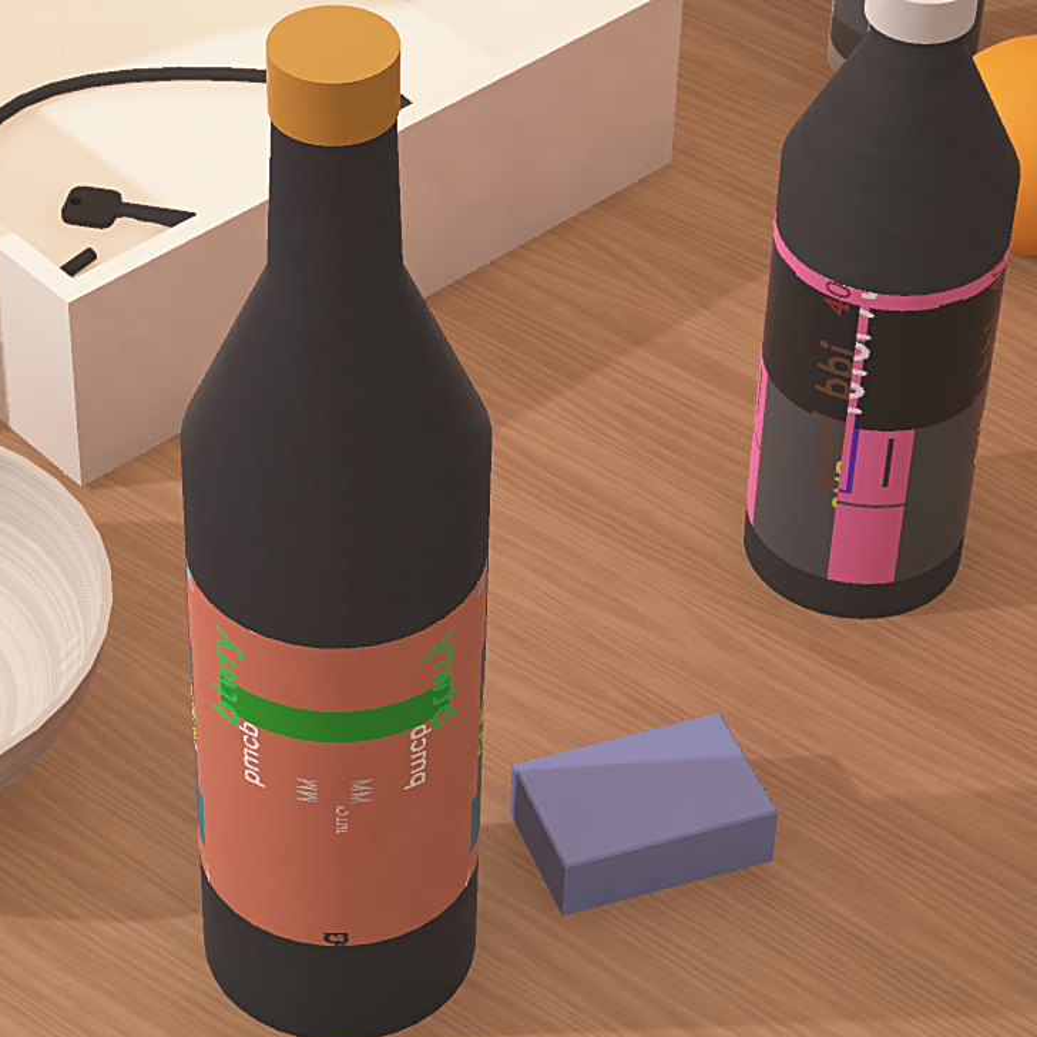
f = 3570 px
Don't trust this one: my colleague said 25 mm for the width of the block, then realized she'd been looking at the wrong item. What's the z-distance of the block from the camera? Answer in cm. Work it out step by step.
Real size ≈ 4.6 cm
Edges: (624, 737), (663, 888)
Size in pixels = sqrt((663 - 624)^2 + (888 - 737)^2) = 156 px
Distance from the camera = focal length * real size / size in pixels = 3570 * 4.6 / 156 = 105.3 cm
